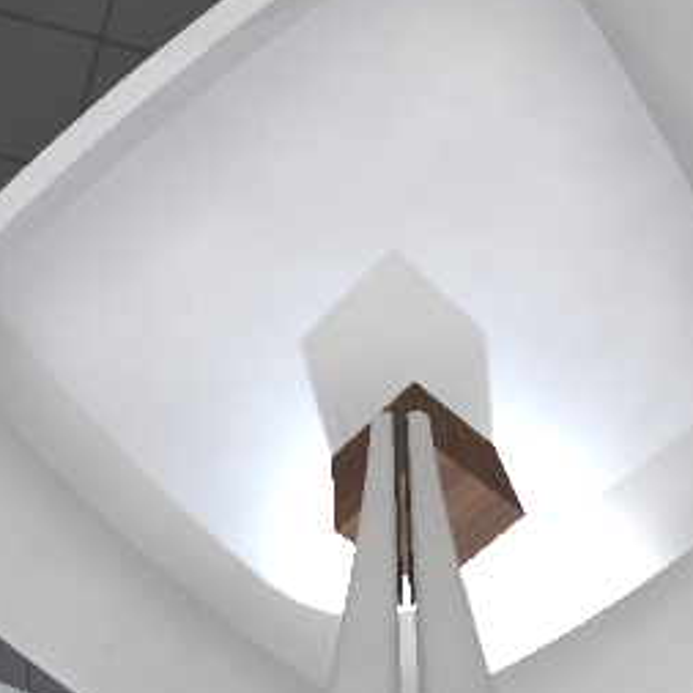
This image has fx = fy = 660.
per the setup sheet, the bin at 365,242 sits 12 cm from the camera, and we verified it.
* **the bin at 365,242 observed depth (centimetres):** 12
